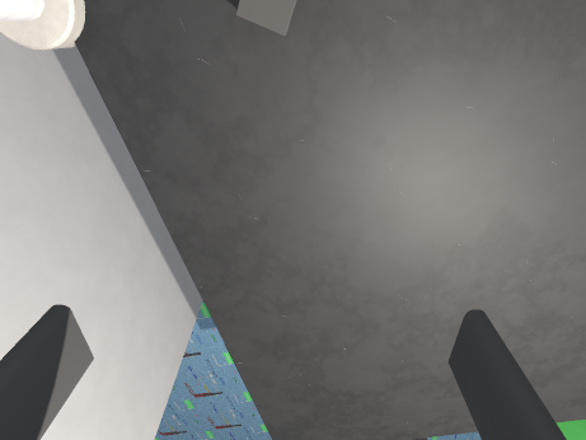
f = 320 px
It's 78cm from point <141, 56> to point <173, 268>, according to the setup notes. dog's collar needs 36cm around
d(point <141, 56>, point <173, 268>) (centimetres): 78
